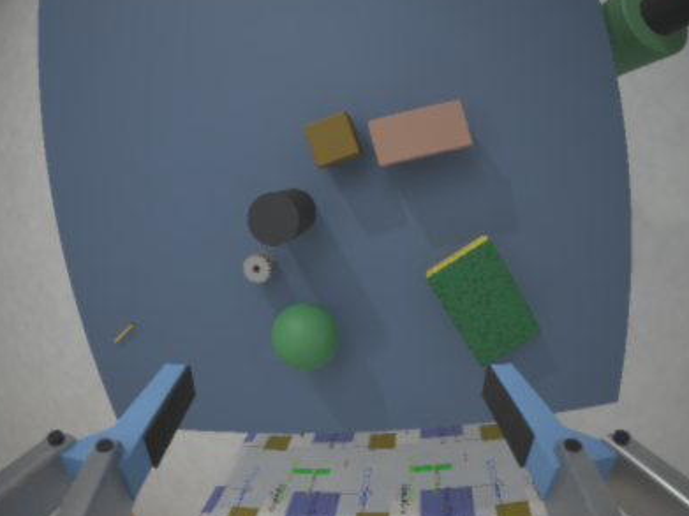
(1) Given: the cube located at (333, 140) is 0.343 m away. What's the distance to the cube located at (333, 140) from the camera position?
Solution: 0.343 m
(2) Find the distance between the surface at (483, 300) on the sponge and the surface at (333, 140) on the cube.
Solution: ~0.2 m
